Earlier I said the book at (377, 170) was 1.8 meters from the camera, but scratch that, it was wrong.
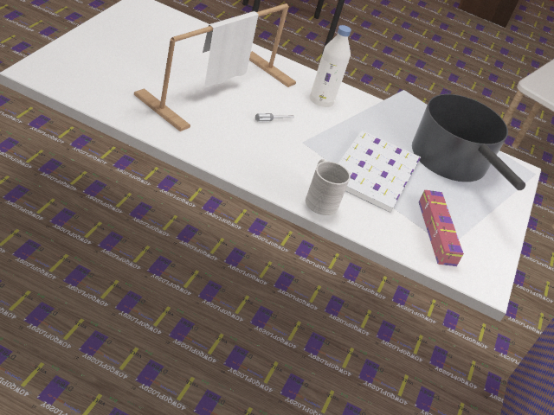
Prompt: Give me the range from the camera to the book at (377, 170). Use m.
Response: The depth is 1.7 meters.

